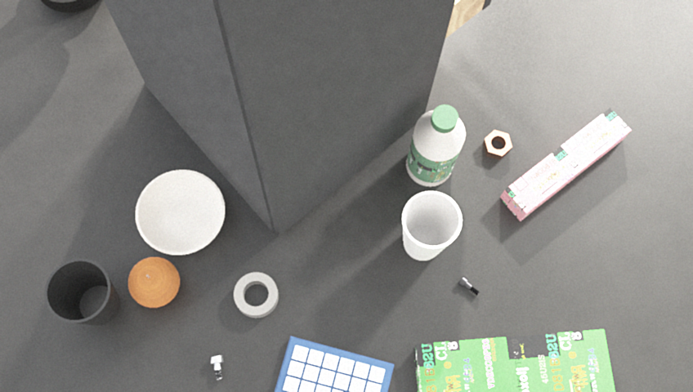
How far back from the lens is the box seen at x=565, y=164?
around 103.4 cm
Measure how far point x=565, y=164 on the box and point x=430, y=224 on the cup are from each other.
around 18.9 cm
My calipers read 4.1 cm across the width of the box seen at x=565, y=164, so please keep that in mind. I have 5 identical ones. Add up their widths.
20.5 cm
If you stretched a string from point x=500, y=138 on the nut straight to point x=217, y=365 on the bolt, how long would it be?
around 46 cm
